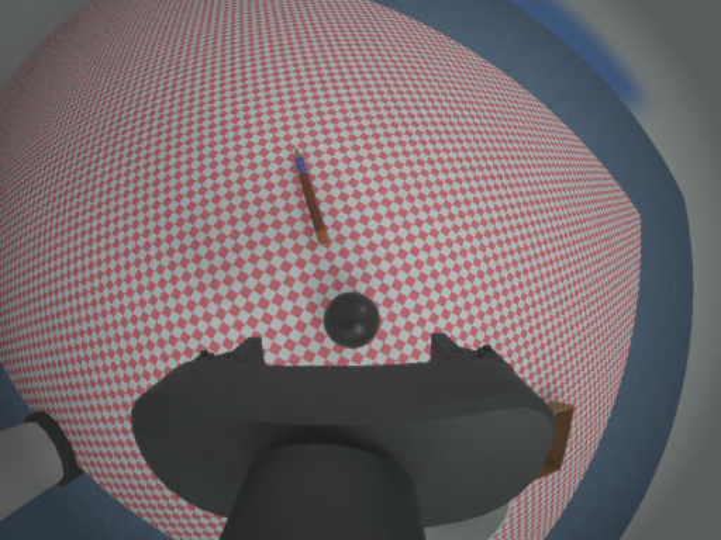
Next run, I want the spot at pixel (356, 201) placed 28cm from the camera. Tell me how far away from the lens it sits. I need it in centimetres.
24.8cm
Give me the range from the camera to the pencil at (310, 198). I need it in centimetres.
23.1cm
